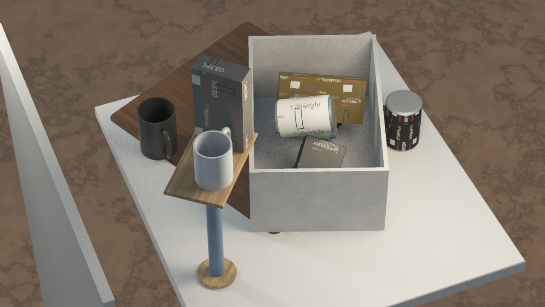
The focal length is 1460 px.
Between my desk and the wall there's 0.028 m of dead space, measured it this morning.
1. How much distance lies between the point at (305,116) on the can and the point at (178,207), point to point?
The vector from the point at (305,116) on the can to the point at (178,207) has a length of 0.32 m.
